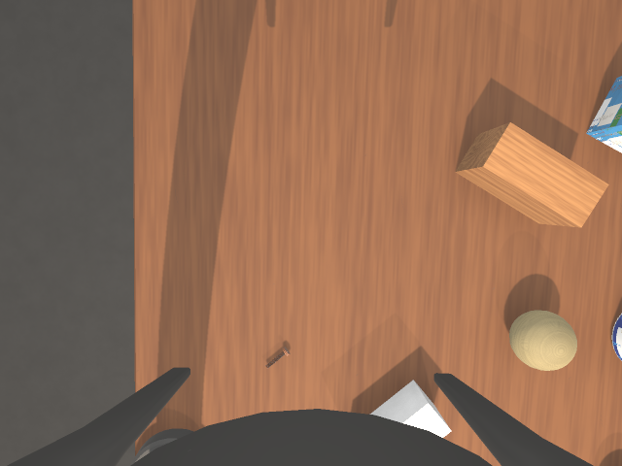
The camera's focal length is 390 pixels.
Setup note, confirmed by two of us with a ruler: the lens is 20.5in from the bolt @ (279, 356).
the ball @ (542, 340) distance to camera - 18.4in
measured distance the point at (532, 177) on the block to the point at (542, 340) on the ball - 7.7in
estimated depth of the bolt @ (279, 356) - 20.5in
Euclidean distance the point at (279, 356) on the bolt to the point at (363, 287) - 5.7in
